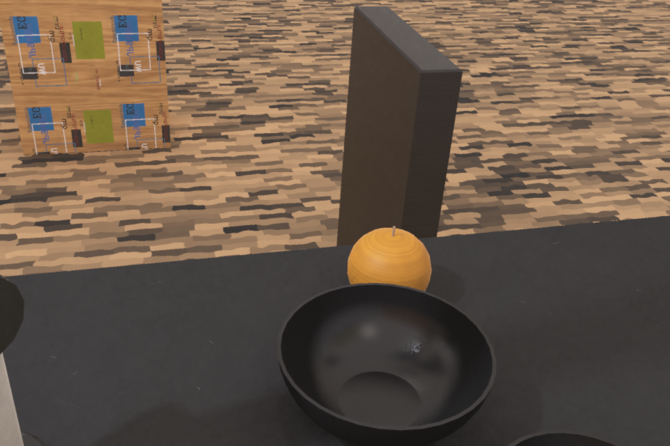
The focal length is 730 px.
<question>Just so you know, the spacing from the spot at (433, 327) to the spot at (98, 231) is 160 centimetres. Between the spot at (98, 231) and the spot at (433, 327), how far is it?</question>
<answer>160 centimetres.</answer>
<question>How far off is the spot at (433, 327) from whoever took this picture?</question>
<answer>62 centimetres.</answer>
